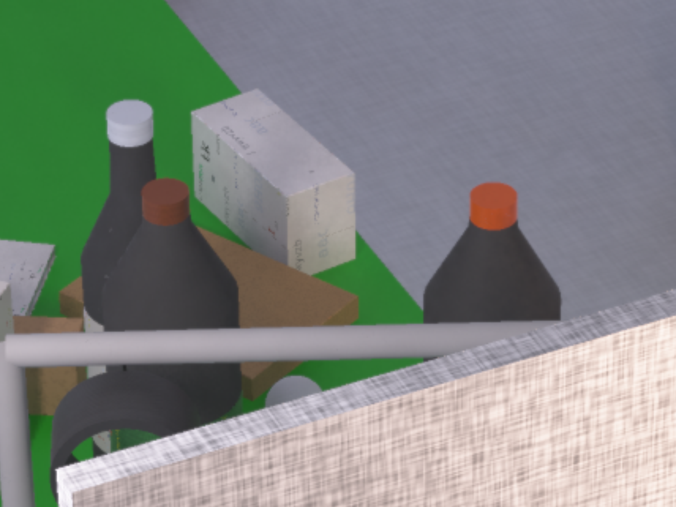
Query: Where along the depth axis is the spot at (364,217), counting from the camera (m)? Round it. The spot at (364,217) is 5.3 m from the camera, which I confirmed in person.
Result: 5.3 m
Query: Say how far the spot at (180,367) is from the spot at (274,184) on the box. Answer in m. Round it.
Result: Approximately 0.5 m
